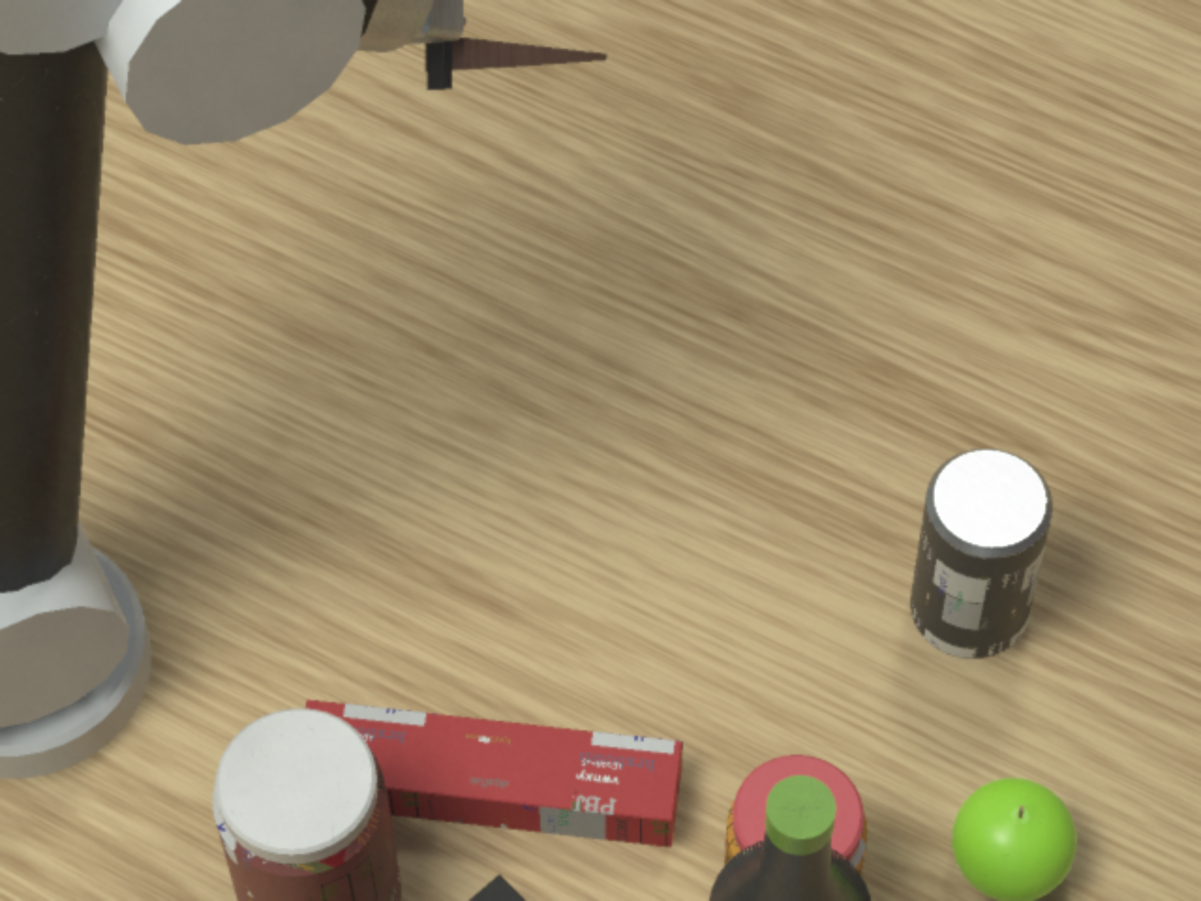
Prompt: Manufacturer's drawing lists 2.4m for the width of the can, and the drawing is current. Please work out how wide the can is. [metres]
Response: Roughly 0.06m. The 2.4m figure must have the wrong number or unit.

